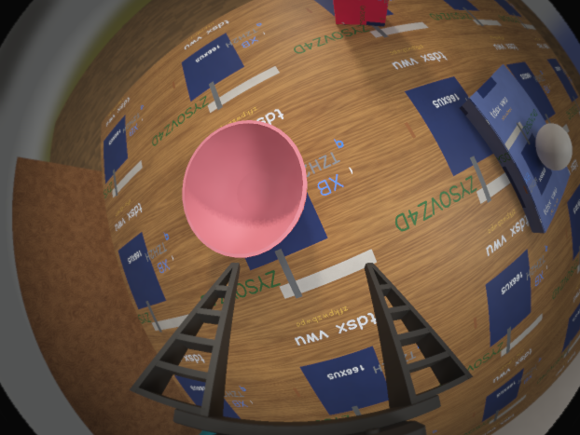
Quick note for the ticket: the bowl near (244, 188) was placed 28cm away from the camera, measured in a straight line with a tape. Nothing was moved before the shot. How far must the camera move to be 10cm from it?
18cm

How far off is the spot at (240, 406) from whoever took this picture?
Approximately 29.3cm

